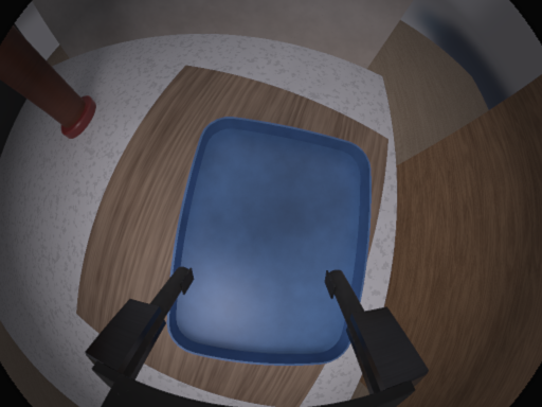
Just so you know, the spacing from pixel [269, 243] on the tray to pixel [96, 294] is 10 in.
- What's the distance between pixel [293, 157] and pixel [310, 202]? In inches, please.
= 2.4
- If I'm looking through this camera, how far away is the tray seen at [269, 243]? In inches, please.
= 8.3
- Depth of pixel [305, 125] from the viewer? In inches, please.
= 9.8
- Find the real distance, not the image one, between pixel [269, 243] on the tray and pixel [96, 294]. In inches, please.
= 10
